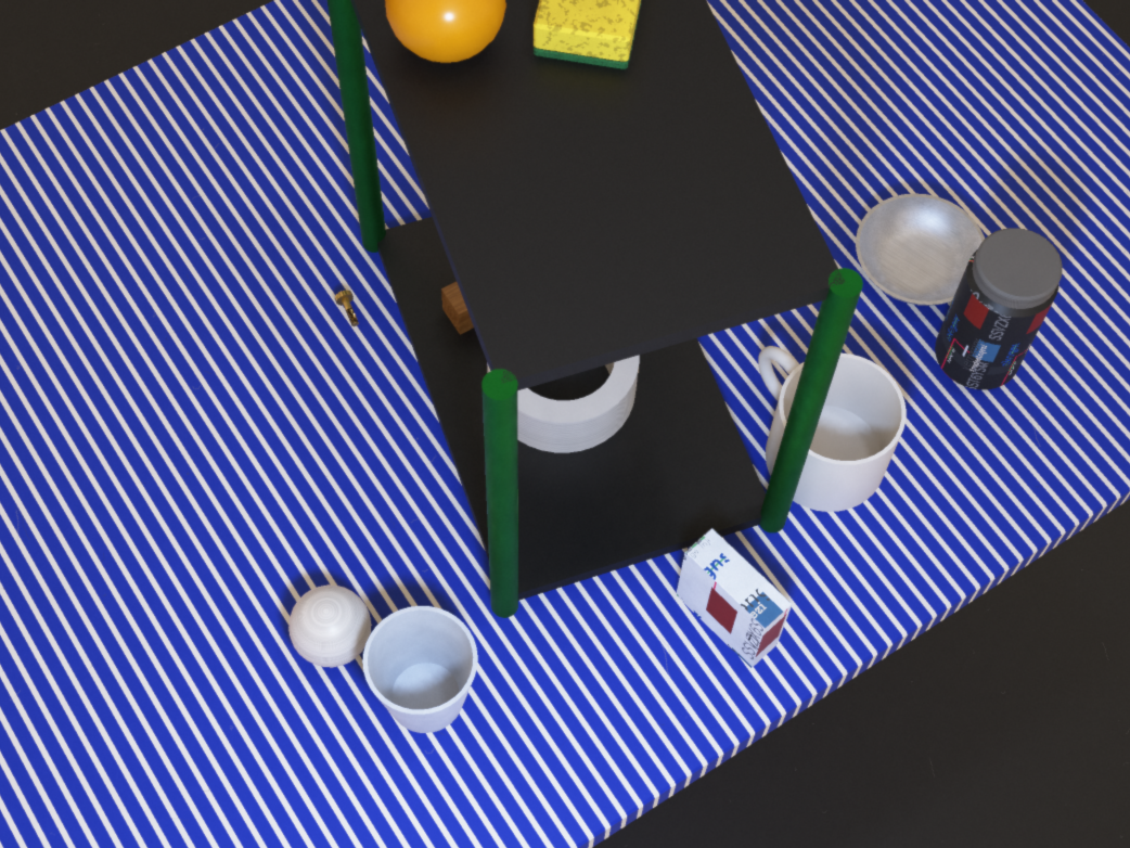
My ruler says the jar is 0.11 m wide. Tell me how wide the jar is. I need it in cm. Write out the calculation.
Physical size ≈ 11.0 cm (from the question)
No estimate is needed, so the answer is 11.0 cm.
